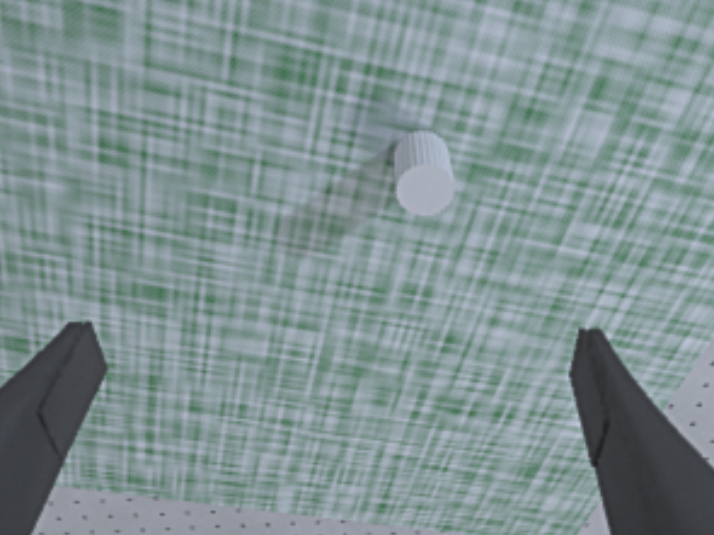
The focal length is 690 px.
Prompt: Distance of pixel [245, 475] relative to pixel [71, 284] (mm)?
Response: Pixel [71, 284] and pixel [245, 475] are 115 mm apart.

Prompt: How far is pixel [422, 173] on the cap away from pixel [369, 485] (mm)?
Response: Measured point to point, pixel [422, 173] on the cap and pixel [369, 485] are 170 mm apart.

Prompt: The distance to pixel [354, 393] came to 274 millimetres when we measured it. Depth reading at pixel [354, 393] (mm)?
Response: Pixel [354, 393] has a depth from the camera of 274 mm.

